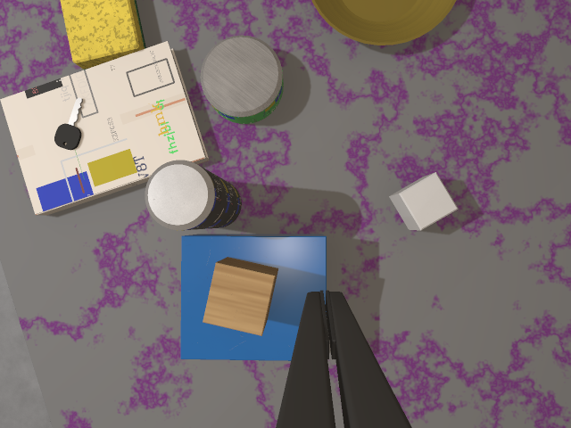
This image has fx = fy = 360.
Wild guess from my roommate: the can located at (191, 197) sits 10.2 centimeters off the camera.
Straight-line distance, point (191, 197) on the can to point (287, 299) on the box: 13.4 centimeters.
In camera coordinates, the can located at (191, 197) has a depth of 26.5 centimeters.
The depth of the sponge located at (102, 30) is 38.4 centimeters.
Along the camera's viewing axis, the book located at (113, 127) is 38.8 centimeters out.
